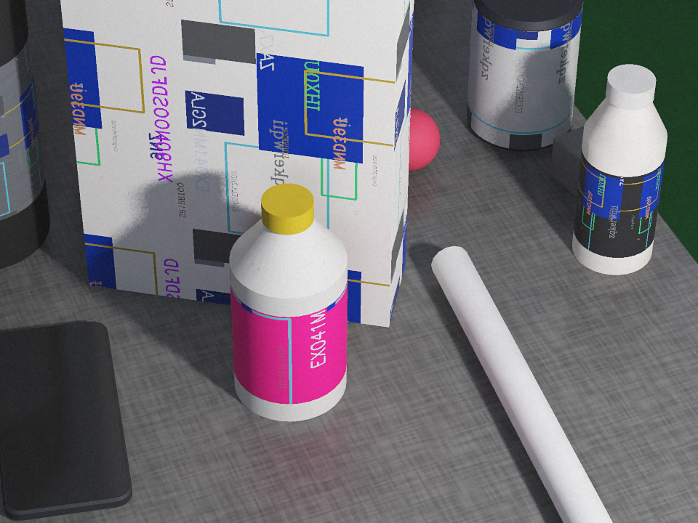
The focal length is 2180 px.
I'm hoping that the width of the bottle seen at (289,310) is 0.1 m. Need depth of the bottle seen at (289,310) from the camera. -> ~1.25 m
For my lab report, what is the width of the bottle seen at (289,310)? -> ~0.07 m
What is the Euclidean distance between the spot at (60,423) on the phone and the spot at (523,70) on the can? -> ~0.39 m
